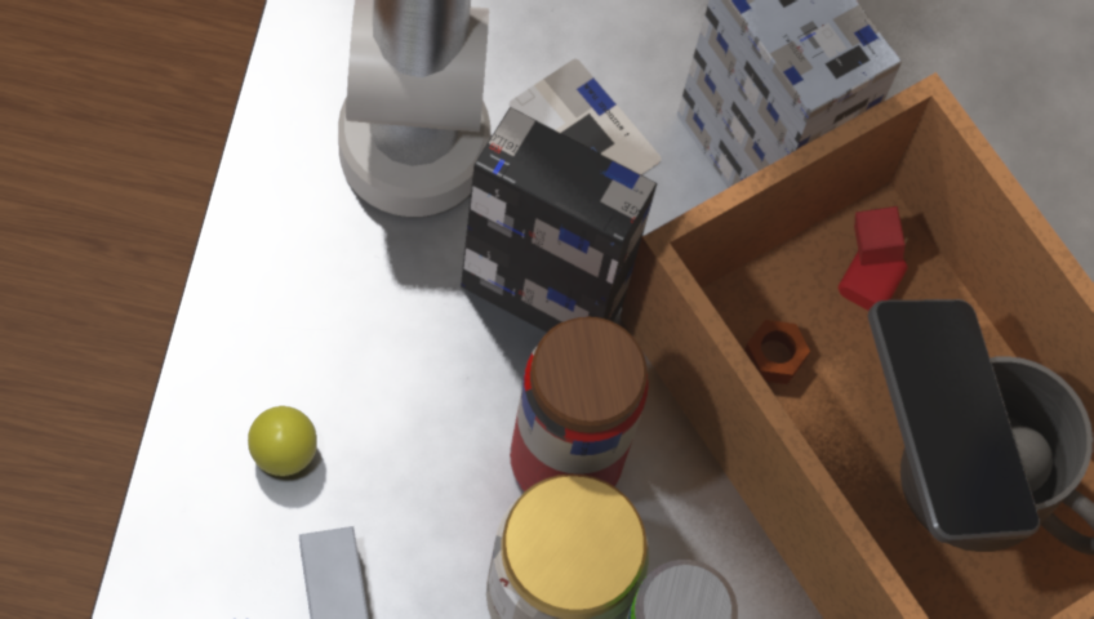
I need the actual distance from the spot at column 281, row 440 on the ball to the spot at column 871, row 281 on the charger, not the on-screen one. Estimated: 0.36 m.
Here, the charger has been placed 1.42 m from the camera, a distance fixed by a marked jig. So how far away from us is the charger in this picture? Depth: 1.42 m.
